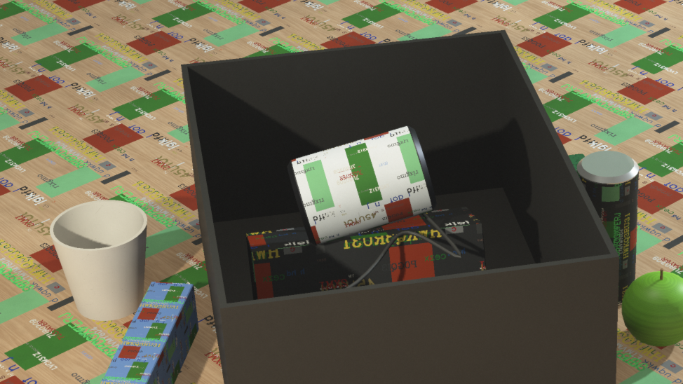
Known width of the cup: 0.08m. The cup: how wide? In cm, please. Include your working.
Real size ≈ 8.0 cm (your figure)
So the width is 8.0 cm.
